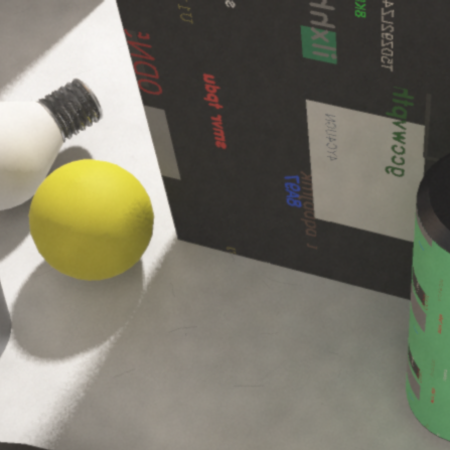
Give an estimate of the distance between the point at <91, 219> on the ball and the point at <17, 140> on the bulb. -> About 7.1 cm, straight-line.
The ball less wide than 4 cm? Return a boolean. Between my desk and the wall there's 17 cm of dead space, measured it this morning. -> false
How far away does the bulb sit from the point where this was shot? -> 45.6 cm.
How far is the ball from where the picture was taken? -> Estimated at 41.8 cm.
